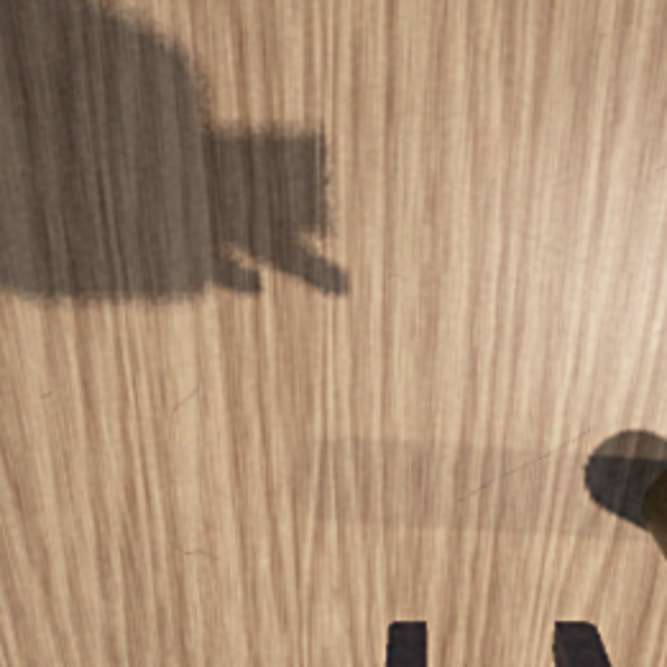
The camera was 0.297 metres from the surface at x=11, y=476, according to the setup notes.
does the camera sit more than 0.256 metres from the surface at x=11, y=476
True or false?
True
